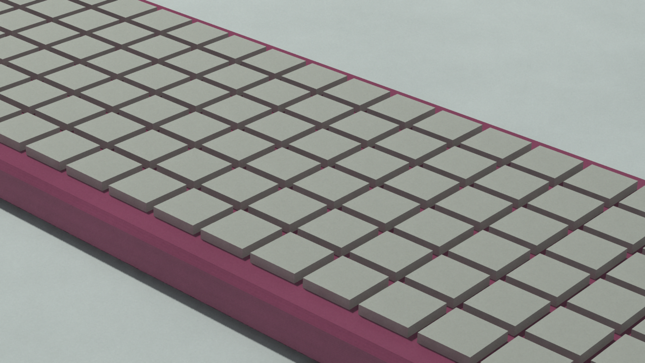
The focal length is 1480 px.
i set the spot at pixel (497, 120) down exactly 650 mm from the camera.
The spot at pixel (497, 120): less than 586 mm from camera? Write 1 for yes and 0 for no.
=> 0
